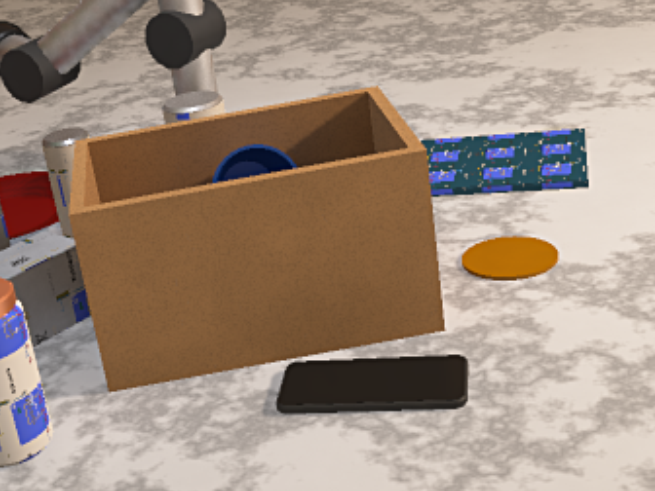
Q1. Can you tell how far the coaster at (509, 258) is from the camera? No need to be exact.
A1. 1.19 m.

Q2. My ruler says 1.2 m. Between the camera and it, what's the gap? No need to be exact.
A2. 1.2 m.

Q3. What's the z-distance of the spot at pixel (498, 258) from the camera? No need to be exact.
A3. 1.2 m.

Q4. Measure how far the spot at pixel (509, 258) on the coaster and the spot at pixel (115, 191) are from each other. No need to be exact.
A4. 0.39 m.

